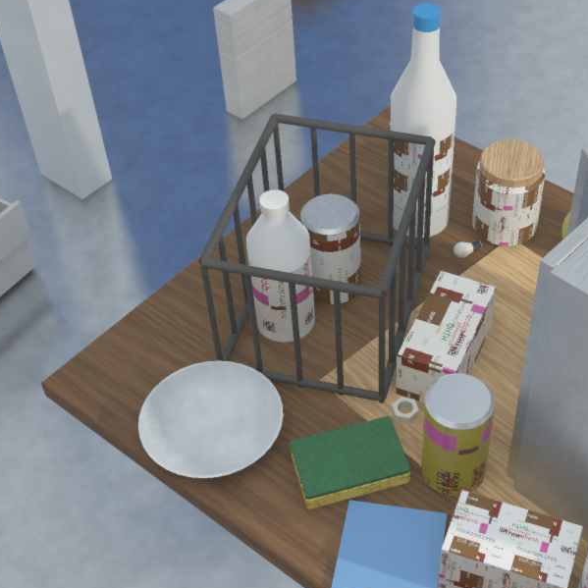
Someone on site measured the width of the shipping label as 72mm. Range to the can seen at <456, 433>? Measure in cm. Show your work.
Physical size ≈ 6.3 cm
Edges: (423, 432), (490, 437)
Size in the image = √((490 - 423)² + (437 - 432)²) = 67 px
Focal length ≈ 1050 px
Distance from the camera = focal length × physical size / size in the image = 1050 × 6.3 / 67 = 98.7 cm
